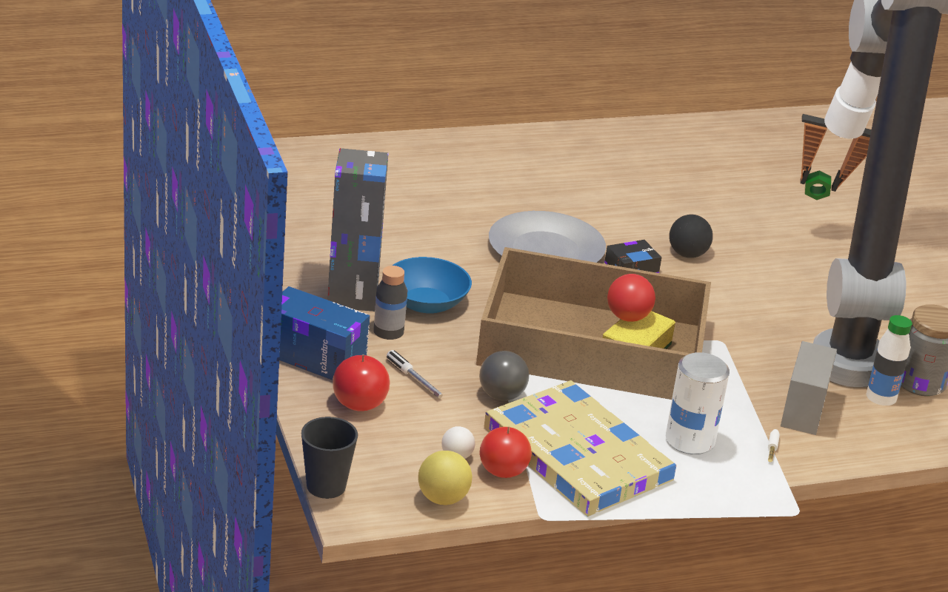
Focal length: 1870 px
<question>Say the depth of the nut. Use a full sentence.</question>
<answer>The camera is separated from the nut by 2.88m.</answer>
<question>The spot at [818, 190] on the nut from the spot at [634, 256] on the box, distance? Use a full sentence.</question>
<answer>The Euclidean distance from the spot at [818, 190] on the nut to the spot at [634, 256] on the box measures 0.32m.</answer>
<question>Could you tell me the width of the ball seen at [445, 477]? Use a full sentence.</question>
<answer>The physical width of the ball seen at [445, 477] comes out to 0.07m.</answer>
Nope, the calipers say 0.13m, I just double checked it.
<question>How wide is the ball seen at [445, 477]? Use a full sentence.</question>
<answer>The ball seen at [445, 477] has a width of 0.13m.</answer>
